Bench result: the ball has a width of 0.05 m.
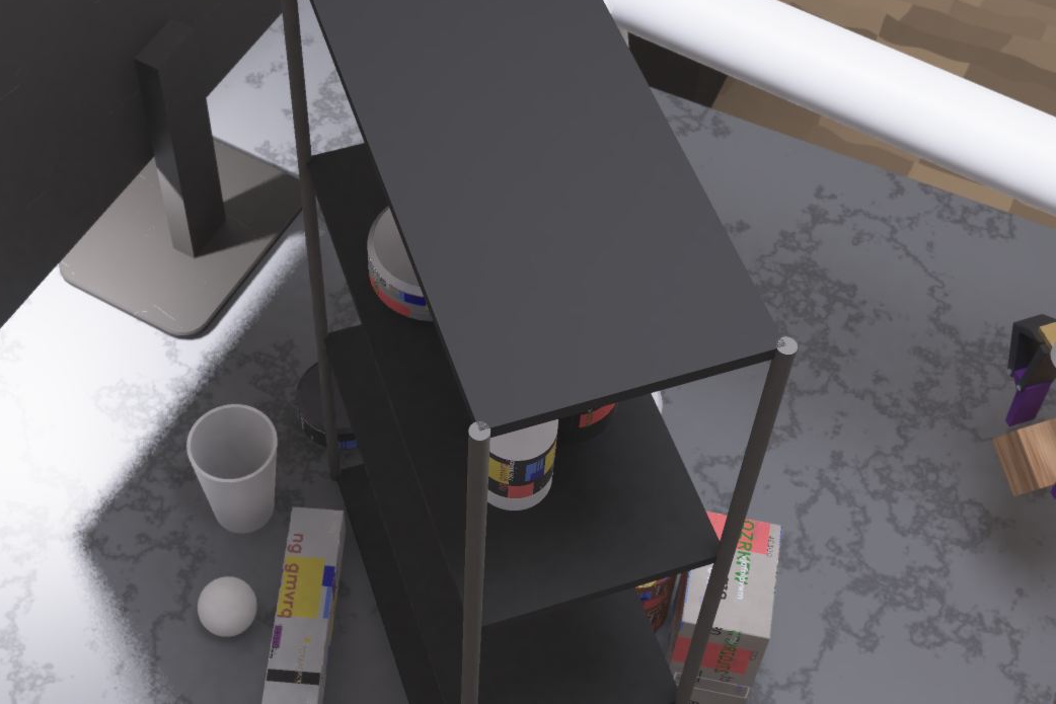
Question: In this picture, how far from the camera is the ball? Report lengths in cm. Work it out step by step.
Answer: True span ≈ 5.0 cm (given)
Edges: (206, 627), (247, 585)
Span in pixels = √((247 − 206)² + (627 − 585)²) = 59 px
Focal length ≈ 1700 px
Depth = focal length × true span ÷ span in pixels = 1700 × 5.0 ÷ 59 = 144.1 cm
